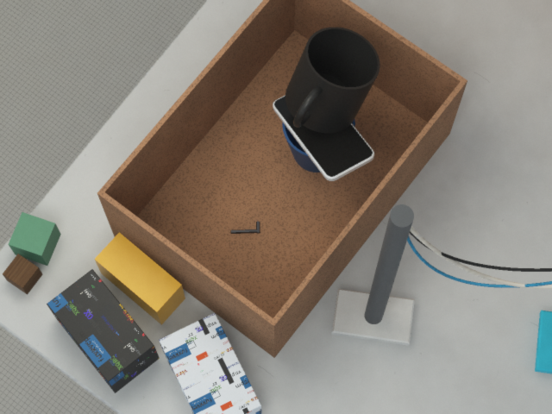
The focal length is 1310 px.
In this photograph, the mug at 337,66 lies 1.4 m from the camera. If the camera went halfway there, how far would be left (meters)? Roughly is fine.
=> 0.7 m
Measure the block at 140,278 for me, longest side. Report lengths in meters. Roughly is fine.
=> 0.1 m
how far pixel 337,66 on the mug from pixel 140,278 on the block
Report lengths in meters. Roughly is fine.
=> 0.3 m
